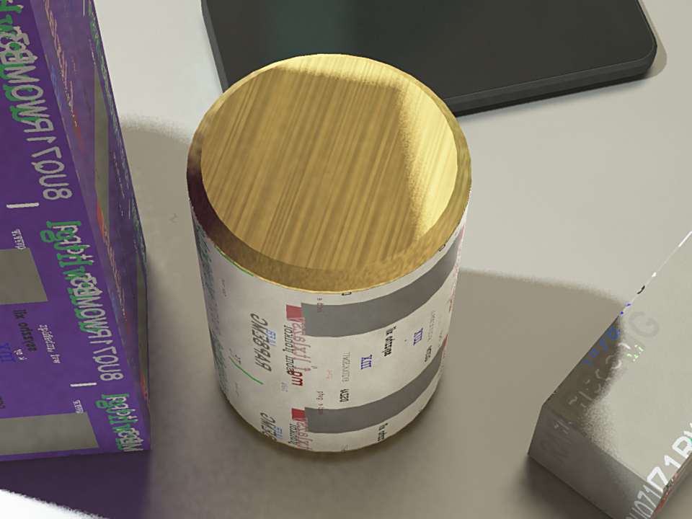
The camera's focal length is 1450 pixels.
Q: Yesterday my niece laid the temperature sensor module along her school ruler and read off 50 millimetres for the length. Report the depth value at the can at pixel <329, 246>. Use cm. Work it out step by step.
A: Physical size ~ 7.2 cm
Edge pixels: (194, 232), (457, 273)
Apparent size = sqrt((457 - 194)**2 + (273 - 232)**2) = 266 px
Depth = focal length * physical size / apparent size = 1450 * 7.2 / 266 = 39.2 cm
